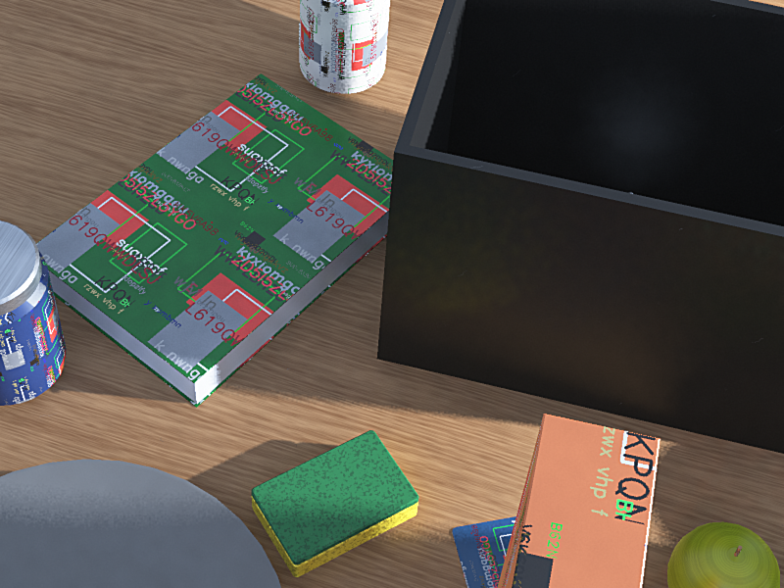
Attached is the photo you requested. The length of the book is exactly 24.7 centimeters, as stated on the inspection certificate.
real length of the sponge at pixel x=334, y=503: 9.6 centimeters
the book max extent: 24.7 centimeters
